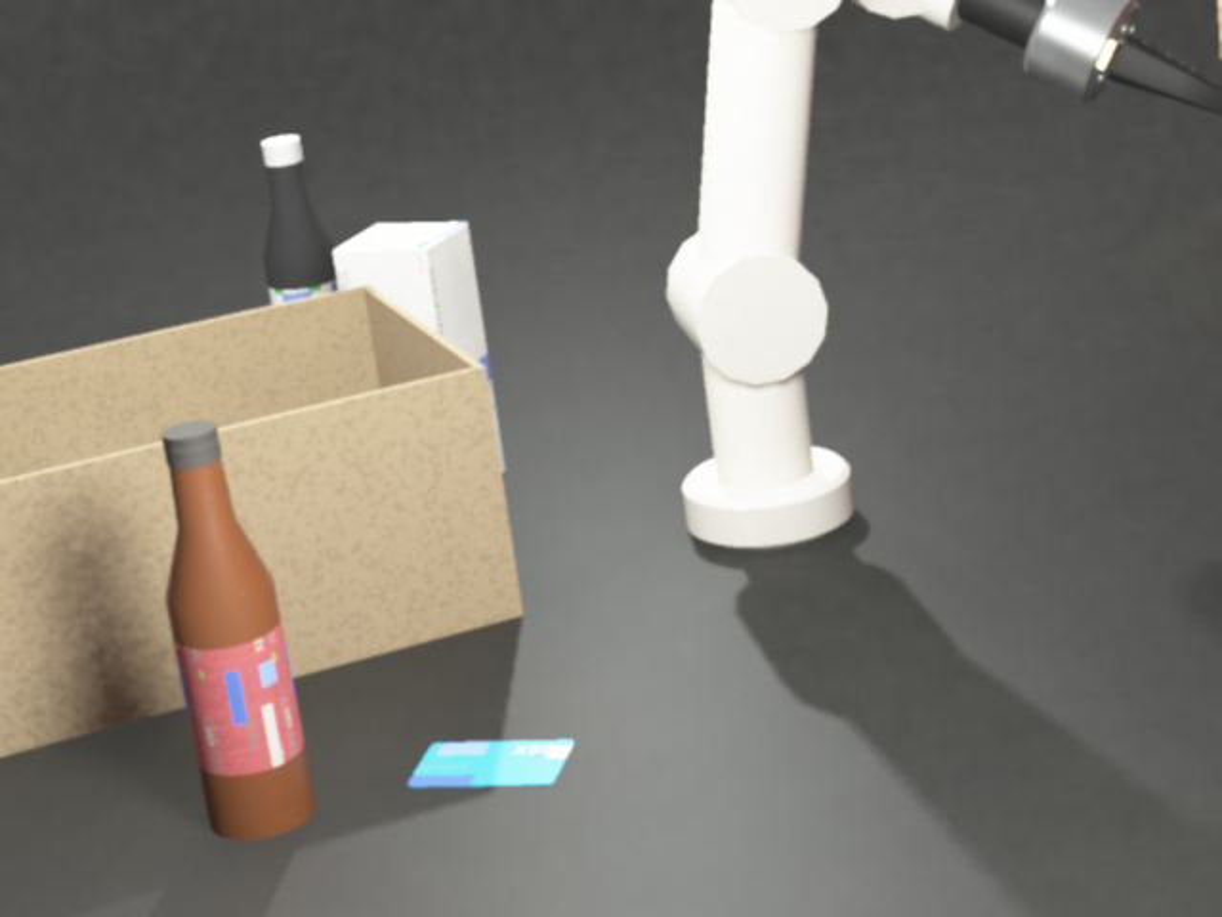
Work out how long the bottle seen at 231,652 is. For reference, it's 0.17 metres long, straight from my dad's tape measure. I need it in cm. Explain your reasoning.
Real span = 17.0 cm (as stated)
Answer: 17.0 cm
